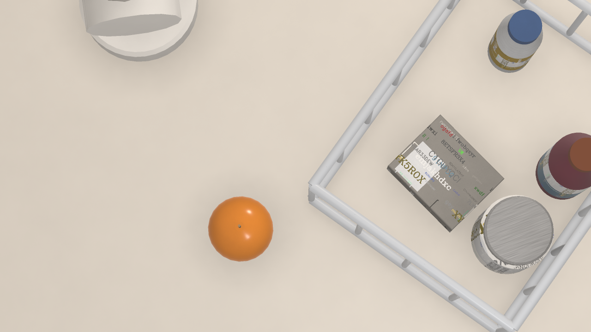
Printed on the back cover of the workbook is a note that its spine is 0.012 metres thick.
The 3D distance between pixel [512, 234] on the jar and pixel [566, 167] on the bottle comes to 0.08 metres.
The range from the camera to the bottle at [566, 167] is 1.65 metres.
